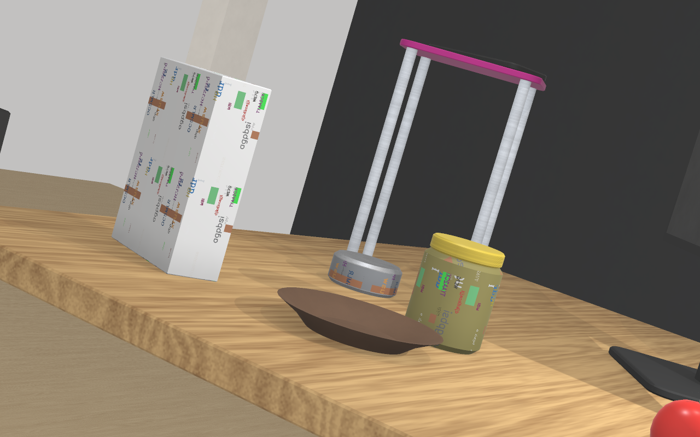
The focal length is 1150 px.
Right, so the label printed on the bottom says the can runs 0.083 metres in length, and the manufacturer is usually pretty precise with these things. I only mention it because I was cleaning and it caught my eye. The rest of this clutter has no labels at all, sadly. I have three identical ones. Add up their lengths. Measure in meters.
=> 0.249 metres
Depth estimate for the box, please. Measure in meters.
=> about 1.116 metres
